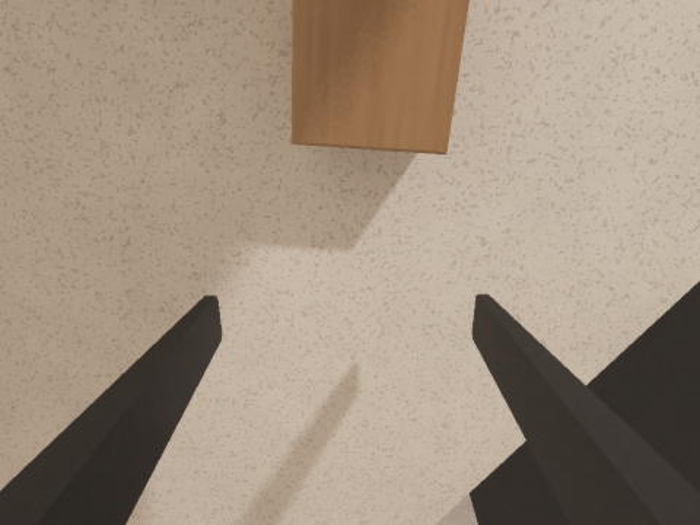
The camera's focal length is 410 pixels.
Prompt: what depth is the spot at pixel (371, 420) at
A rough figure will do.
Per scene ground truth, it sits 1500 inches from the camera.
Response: About 7 inches, going by the photo. Is 1500 inches a typo?

